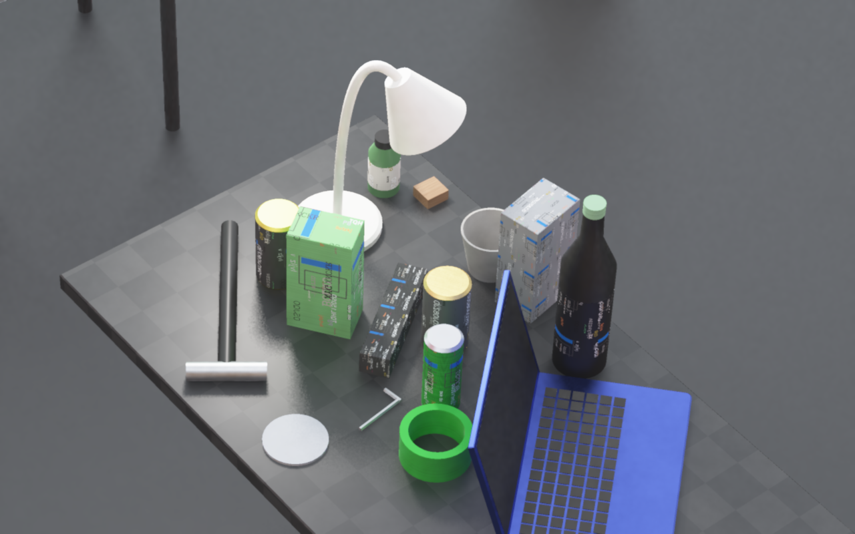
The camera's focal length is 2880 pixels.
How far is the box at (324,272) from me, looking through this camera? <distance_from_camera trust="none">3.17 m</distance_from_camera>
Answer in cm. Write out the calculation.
Physical size ≈ 10.5 cm
Endpoints: (286, 271), (362, 273)
Apparent size = √((362 − 286)² + (273 − 271)²) = 76 px
Distance = focal length × physical size / apparent size = 2880 × 10.5 / 76 = 397.9 cm
